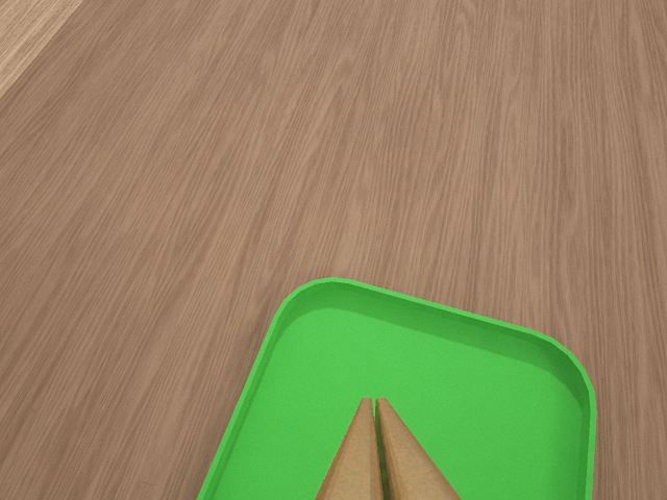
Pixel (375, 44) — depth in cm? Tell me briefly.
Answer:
The scene depth at pixel (375, 44) is 38.2 cm.
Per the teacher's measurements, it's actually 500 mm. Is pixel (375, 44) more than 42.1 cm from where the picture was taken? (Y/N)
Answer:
Y
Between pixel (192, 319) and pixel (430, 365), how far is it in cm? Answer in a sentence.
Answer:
The segment joining pixel (430, 365) and pixel (192, 319) has a length of 17.9 cm.
